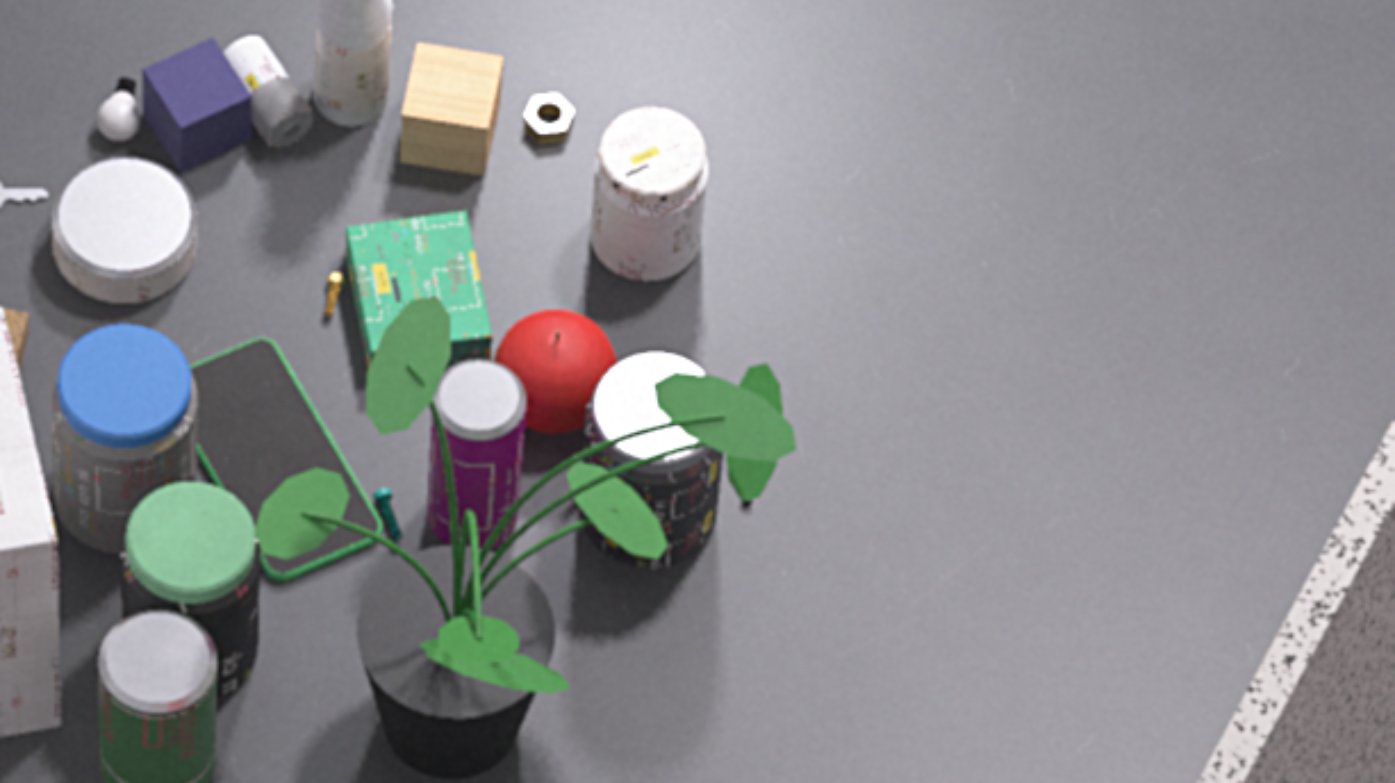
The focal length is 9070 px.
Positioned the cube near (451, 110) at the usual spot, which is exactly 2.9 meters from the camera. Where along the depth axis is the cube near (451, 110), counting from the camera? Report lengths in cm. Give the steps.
Distance from the camera ≈ 290.0 cm, as given
So the depth is 290.0 cm.
